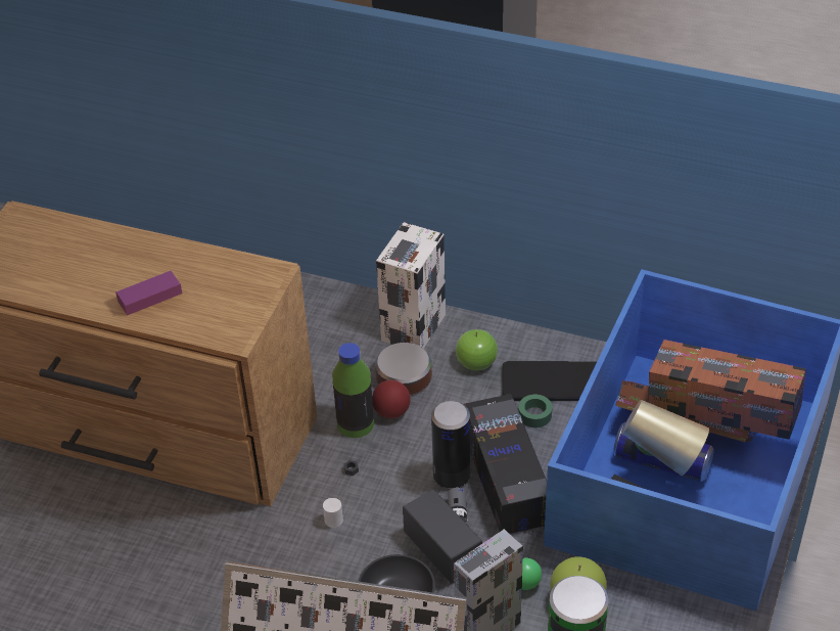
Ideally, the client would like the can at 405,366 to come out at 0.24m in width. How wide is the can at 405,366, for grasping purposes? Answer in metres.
0.09
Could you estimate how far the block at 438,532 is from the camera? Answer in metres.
2.13
